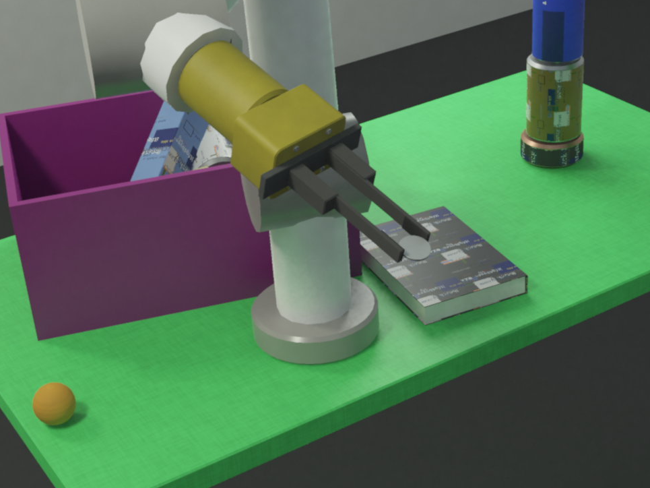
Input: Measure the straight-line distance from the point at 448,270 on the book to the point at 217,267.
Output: 0.263 m
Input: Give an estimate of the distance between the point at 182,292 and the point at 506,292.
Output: 0.368 m
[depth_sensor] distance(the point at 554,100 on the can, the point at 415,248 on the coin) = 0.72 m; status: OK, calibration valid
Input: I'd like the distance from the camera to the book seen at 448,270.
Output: 1.323 m
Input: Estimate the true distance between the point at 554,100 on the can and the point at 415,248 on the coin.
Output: 0.72 m
